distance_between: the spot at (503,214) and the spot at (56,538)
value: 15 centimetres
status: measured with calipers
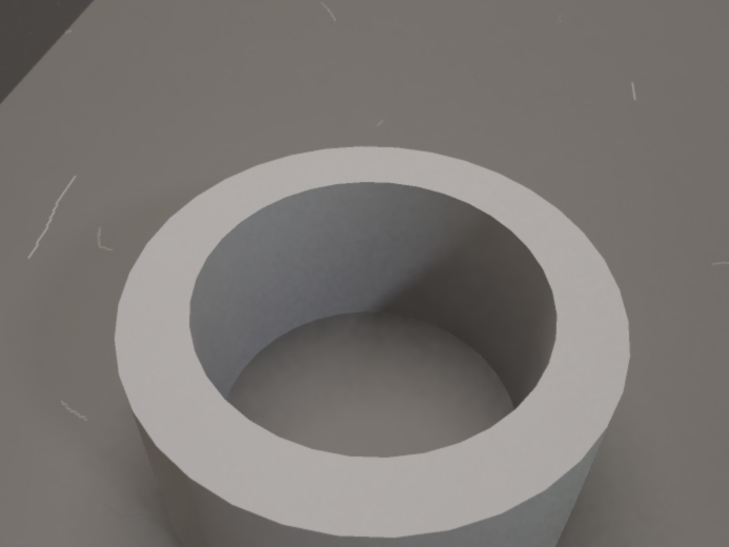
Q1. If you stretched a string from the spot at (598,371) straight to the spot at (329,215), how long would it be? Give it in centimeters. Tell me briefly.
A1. A string stretched from the spot at (598,371) to the spot at (329,215) would measure 9 centimetres.

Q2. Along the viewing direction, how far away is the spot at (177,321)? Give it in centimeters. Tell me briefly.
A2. The spot at (177,321) is at a depth of 18 centimetres.

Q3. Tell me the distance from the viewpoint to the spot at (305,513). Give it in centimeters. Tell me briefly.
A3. The spot at (305,513) has a depth from the camera of 15 centimetres.

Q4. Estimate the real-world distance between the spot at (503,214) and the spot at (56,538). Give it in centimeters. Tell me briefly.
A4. Going straight from the spot at (503,214) to the spot at (56,538) covers 15 centimetres.

